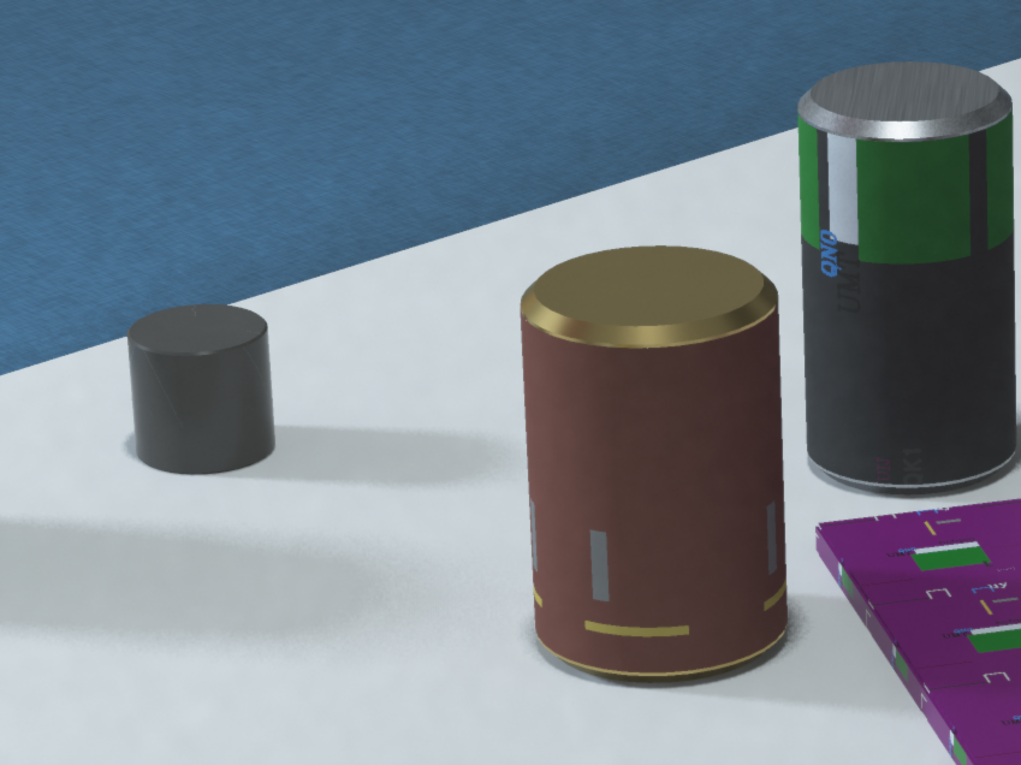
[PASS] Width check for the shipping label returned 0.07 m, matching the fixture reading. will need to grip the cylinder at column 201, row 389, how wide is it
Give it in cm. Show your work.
Distance ≈ 178.5 cm
Edges: (131, 394), (271, 384)
Size in pixels = √((271 - 131)² + (394 - 384)²) = 140 px
Focal length ≈ 5650 px
Physical size = distance × size in pixels / focal length = 178.5 × 140 / 5650 = 4.4 cm
